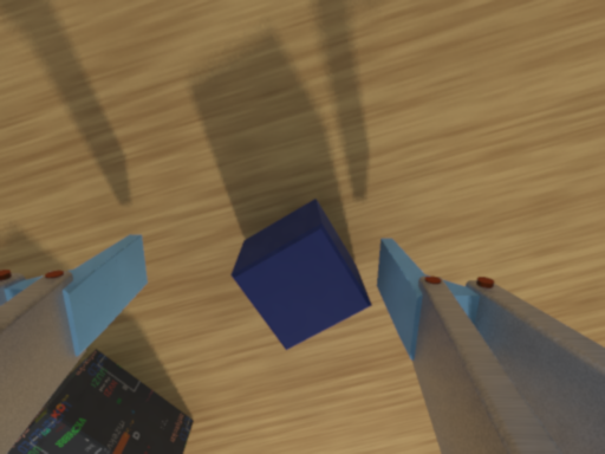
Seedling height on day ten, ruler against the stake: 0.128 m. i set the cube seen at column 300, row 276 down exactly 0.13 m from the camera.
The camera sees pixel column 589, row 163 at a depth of 0.158 m.
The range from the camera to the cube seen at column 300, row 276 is 0.13 m.
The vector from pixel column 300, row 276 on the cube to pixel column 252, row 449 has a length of 0.137 m.
